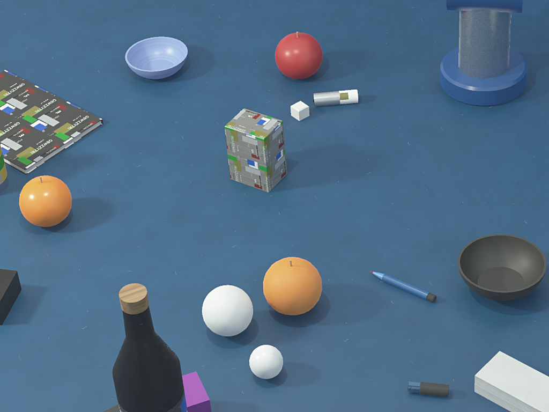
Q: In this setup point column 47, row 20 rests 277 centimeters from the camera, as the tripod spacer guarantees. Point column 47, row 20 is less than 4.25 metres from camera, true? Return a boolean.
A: True
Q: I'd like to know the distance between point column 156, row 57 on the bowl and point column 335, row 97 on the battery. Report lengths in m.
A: 0.37 metres
